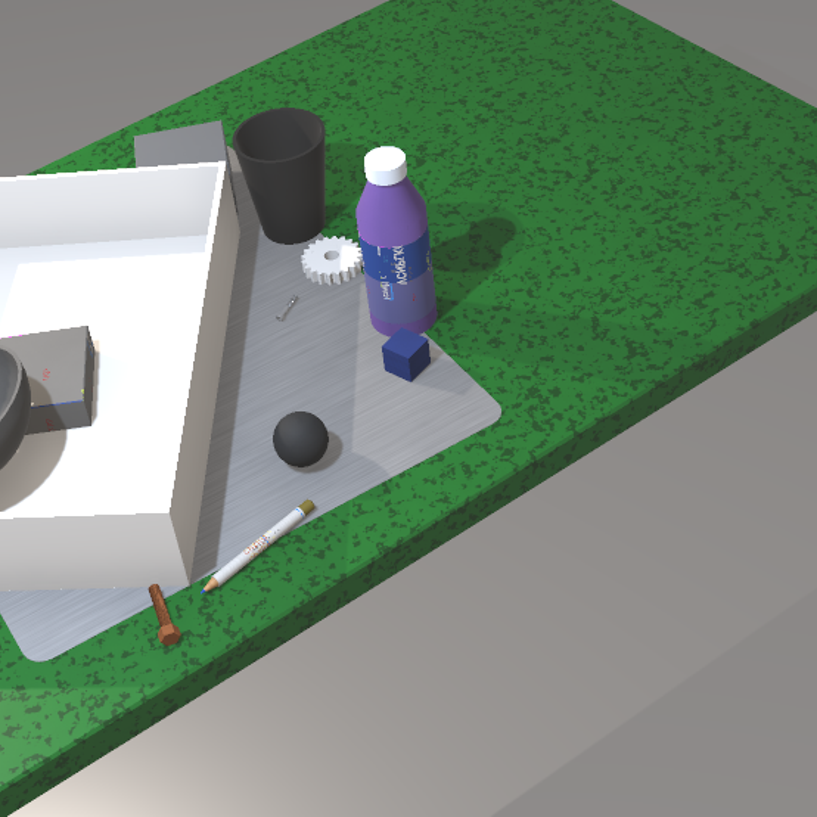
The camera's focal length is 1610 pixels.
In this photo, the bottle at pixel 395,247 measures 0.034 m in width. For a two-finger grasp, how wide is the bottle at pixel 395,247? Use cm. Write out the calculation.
Physical size ≈ 3.4 cm (as stated)
No estimate is needed, so the answer is 3.4 cm.
